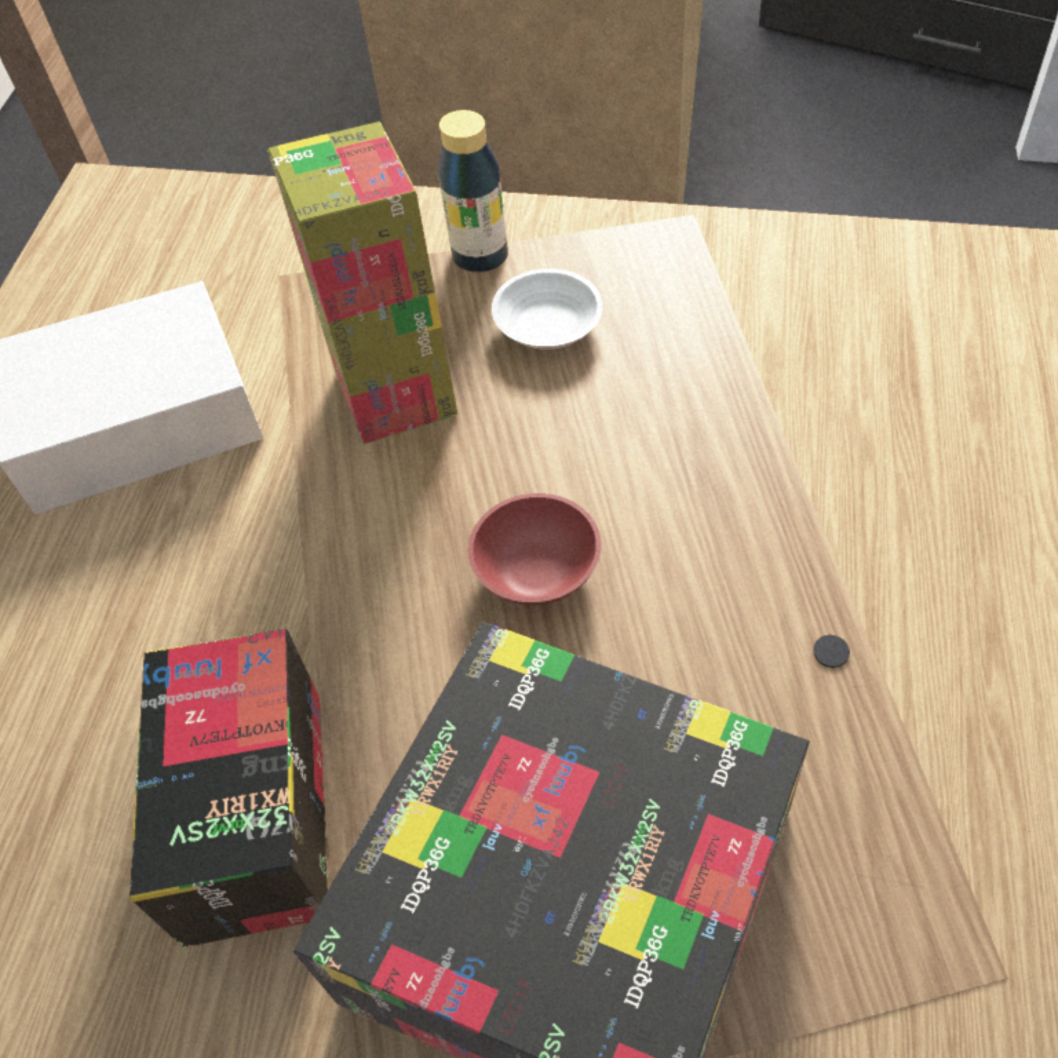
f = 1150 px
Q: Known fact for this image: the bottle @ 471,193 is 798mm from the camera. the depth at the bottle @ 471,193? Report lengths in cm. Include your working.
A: Distance from the camera = 79.8 cm (given)
No estimate is needed, so the answer is 79.8 cm.
